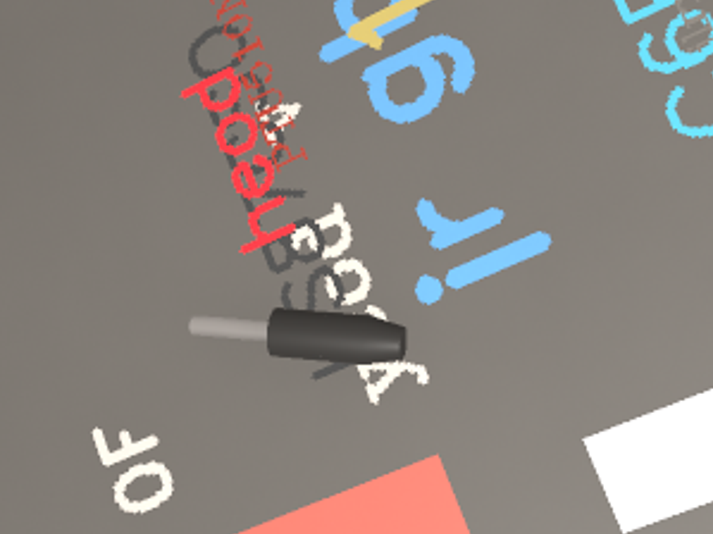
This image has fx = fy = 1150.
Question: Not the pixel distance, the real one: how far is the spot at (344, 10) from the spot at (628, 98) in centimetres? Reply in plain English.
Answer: I get 6 cm.

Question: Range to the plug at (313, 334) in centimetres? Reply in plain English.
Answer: About 22 cm.

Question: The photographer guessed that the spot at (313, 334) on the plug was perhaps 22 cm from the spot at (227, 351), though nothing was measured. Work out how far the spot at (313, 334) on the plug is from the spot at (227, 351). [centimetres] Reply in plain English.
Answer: approx 2 cm

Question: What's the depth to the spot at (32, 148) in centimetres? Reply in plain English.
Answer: 25 cm from the camera.

